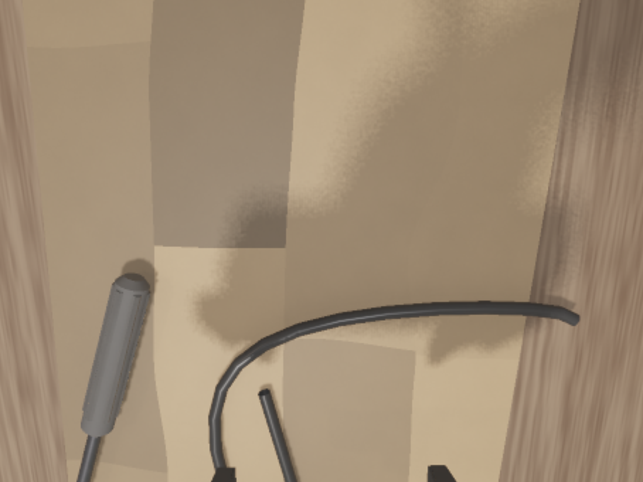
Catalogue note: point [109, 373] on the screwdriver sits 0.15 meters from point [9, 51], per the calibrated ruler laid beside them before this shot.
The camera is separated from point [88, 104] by 0.21 meters.
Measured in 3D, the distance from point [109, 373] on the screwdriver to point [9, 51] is 0.15 meters.
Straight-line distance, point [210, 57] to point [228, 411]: 0.17 meters.
